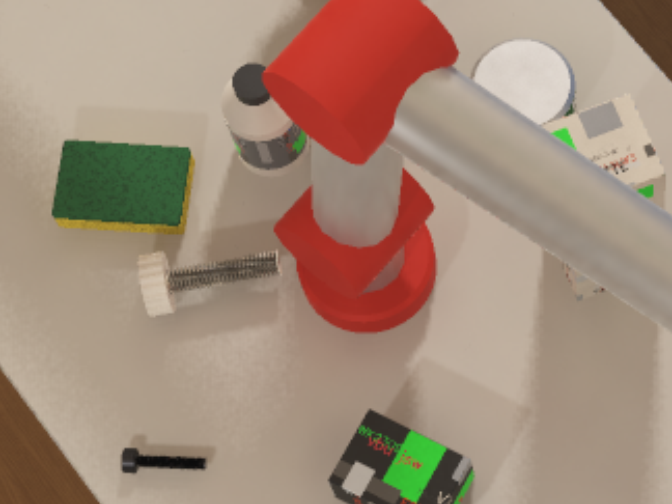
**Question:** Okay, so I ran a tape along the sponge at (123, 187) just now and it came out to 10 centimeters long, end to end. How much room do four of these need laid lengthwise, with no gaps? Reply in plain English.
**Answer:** That comes to 40 centimeters.

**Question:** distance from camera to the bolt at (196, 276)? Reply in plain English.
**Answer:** The camera is separated from the bolt at (196, 276) by 175 centimeters.

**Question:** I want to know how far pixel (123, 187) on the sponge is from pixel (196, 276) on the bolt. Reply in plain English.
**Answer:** Pixel (123, 187) on the sponge and pixel (196, 276) on the bolt are 9 centimeters apart.

